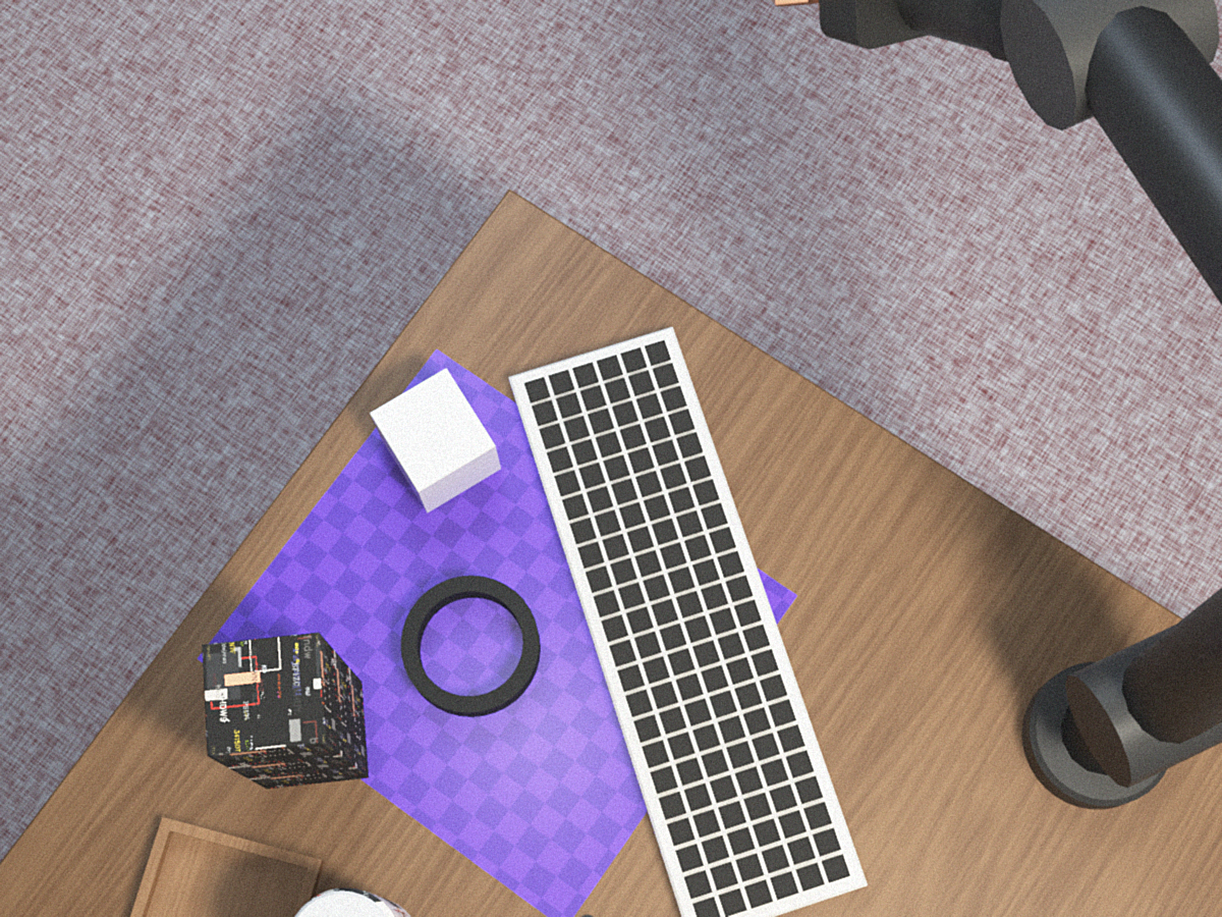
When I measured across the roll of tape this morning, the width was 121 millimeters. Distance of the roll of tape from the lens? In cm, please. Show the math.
Real size ≈ 12.1 cm (your figure)
Opposite edges: (408, 677), (532, 615)
Size in pixels = √((532 − 408)² + (677 − 615)²) = 139 px
Focal length ≈ 1900 px
Depth = focal length × real size ÷ size in pixels = 1900 × 12.1 ÷ 139 = 165.4 cm
